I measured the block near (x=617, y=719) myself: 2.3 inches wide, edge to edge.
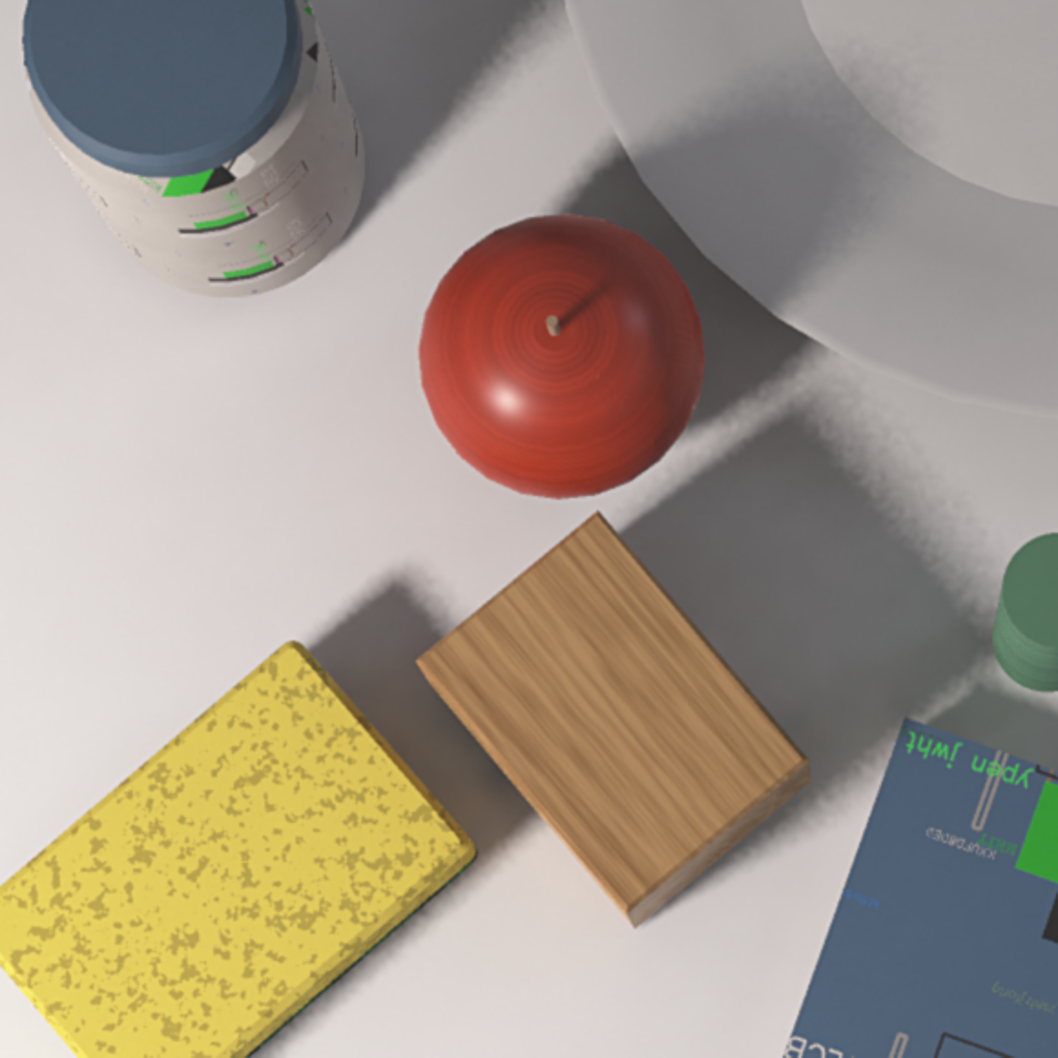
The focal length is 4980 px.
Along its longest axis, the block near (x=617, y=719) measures 3.3 inches.
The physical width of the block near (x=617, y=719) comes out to 2.3 inches.
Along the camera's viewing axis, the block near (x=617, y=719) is 47.8 inches out.
